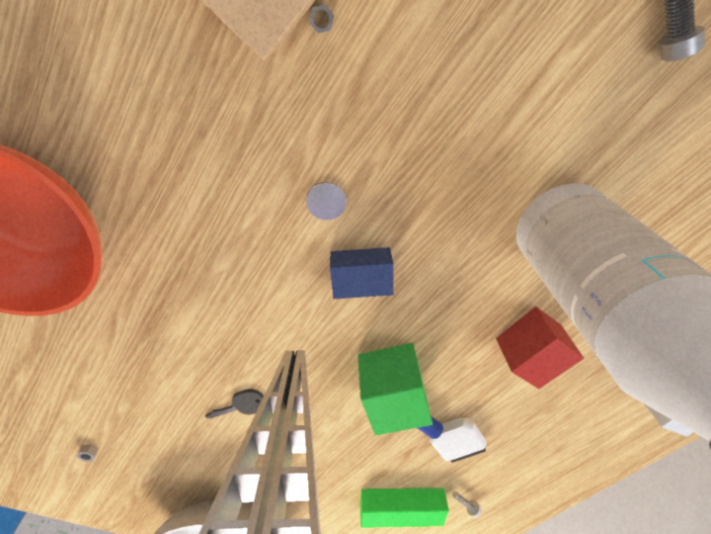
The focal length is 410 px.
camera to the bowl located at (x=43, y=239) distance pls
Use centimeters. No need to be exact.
23 cm

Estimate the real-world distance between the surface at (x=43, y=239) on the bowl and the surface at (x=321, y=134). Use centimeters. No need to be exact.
16 cm

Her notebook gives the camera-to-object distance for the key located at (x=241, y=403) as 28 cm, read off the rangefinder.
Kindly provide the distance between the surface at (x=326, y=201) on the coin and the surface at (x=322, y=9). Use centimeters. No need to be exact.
8 cm

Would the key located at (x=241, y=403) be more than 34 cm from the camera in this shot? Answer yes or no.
no

